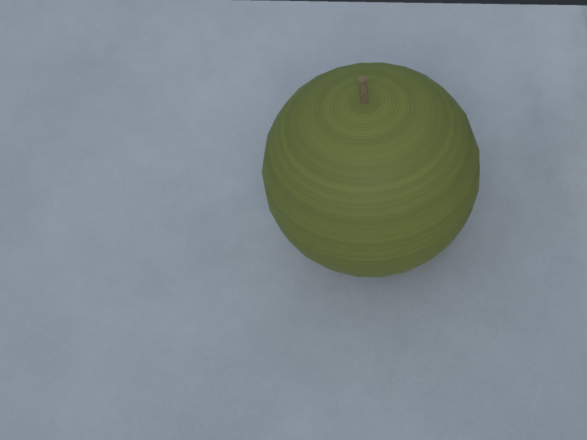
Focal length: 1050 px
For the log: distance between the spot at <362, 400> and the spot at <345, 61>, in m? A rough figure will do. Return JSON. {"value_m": 0.15}
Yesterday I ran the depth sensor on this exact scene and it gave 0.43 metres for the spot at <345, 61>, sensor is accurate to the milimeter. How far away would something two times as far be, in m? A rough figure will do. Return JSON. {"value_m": 0.86}
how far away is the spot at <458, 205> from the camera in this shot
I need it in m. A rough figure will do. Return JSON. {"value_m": 0.33}
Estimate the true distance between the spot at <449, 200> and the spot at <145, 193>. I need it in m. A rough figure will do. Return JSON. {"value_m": 0.13}
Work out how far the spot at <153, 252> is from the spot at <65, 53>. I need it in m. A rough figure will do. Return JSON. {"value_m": 0.12}
